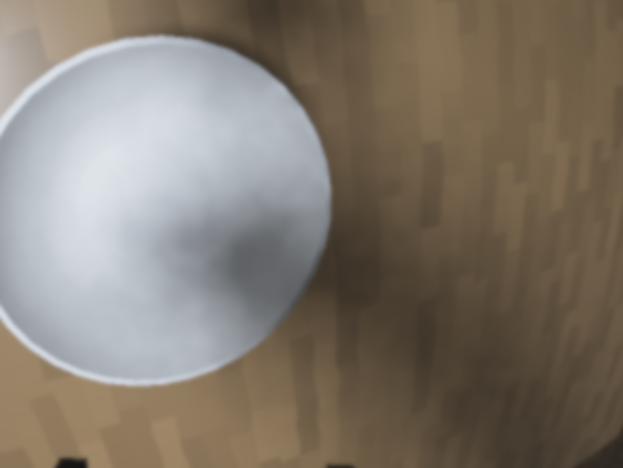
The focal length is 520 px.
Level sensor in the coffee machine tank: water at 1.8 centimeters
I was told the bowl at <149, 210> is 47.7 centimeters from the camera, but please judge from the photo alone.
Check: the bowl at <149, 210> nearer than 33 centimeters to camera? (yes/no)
Yes
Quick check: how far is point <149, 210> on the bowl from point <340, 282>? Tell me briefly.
Roughly 12.9 centimeters.
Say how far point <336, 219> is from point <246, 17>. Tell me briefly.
12.5 centimeters or so.
